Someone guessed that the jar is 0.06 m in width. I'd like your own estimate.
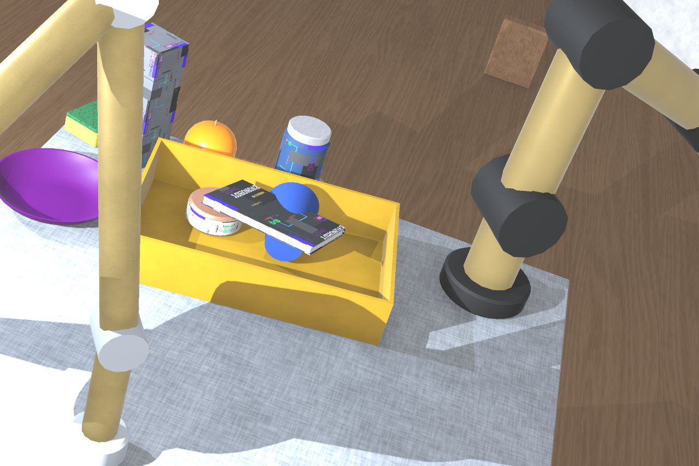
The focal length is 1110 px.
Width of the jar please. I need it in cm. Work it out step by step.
Depth: about 172.0 cm
Endpoints: (282, 139), (327, 152)
Size in pixels = sqrt((327 - 282)^2 + (152 - 139)^2) = 47 px
Real size = depth * size in pixels / focal length = 172.0 * 47 / 1110 = 7.3 cm
